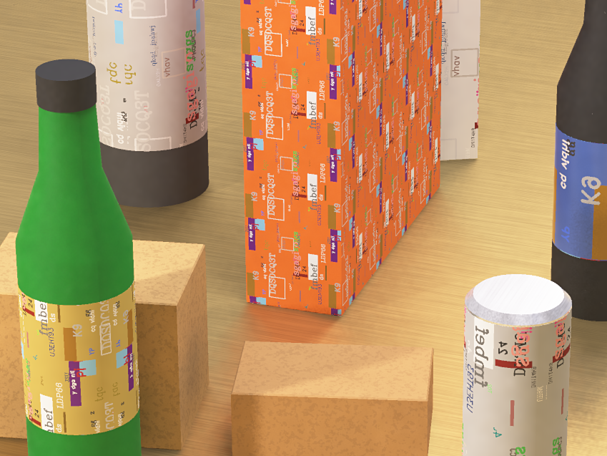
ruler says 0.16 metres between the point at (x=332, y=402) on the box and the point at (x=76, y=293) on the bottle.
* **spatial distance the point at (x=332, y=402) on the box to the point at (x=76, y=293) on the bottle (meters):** 0.16
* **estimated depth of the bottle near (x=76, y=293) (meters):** 1.33
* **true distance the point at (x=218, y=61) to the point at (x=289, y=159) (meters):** 0.43
